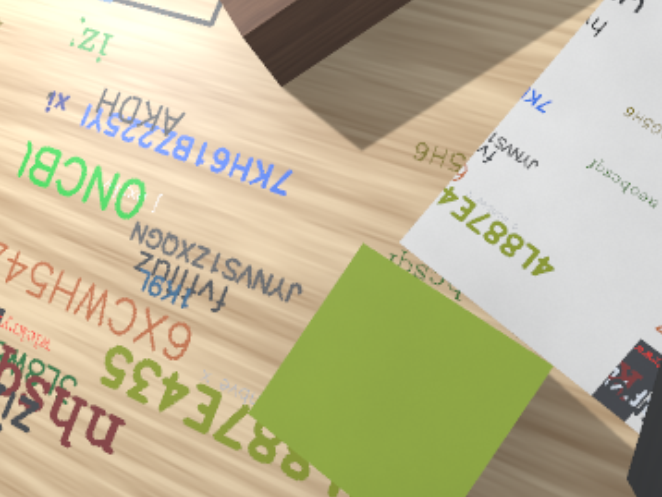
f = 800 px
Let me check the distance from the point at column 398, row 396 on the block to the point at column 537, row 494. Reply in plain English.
roughly 7.3 centimeters
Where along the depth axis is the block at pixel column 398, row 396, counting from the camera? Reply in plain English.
The camera is 21.7 centimeters from the block at pixel column 398, row 396.
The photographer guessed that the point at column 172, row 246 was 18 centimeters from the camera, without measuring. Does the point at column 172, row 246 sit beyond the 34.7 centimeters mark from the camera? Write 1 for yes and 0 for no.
0
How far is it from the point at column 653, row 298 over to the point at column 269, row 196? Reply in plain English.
Around 13 centimeters, point to point.
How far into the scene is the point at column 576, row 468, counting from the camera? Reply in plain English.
About 25.9 centimeters.
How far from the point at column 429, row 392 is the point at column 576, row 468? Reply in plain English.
Roughly 7.2 centimeters in a straight line.
